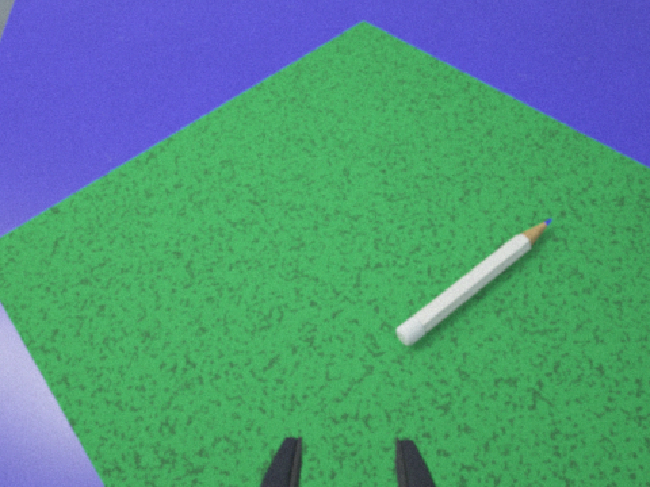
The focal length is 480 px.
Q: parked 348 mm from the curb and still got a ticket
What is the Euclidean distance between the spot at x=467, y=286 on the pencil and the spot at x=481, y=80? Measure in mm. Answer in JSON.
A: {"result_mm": 191}
